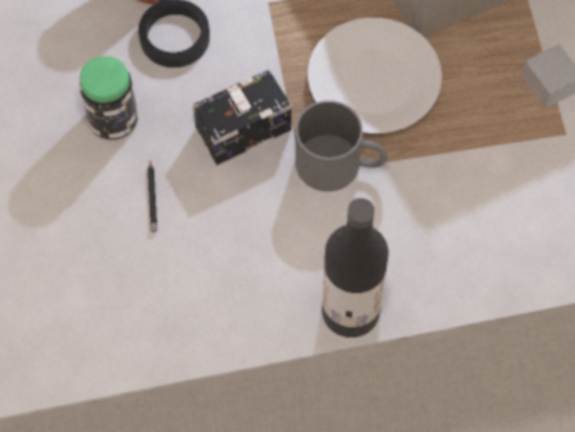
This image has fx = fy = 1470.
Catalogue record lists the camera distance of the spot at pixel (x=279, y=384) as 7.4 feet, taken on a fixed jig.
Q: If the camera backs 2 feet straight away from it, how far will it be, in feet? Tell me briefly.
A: It works out to 9.4 feet.
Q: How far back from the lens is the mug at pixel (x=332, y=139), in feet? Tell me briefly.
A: That's 5.6 feet.
